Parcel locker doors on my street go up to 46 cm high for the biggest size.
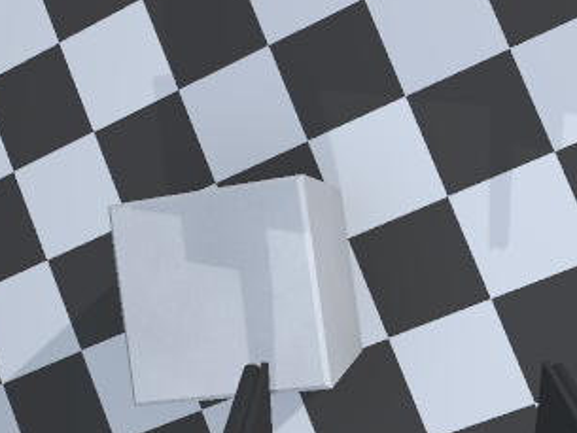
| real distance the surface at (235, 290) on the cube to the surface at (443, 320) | 6.7 cm |
